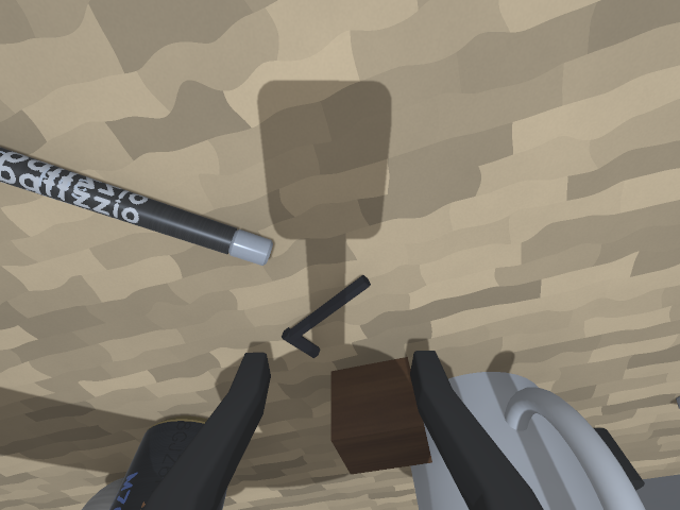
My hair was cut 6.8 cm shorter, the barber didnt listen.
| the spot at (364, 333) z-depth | 14.7 cm. |
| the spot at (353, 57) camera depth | 8.6 cm. |
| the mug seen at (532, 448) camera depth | 13.5 cm. |
